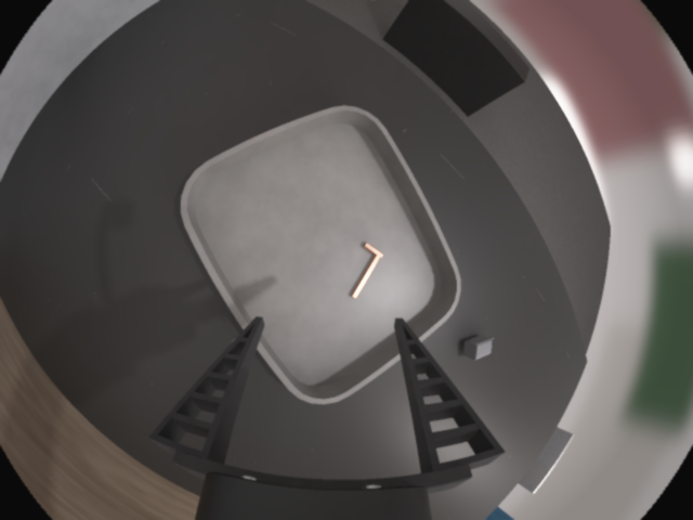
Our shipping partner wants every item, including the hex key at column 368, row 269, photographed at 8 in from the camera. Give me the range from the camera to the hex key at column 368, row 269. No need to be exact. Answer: Around 10 in
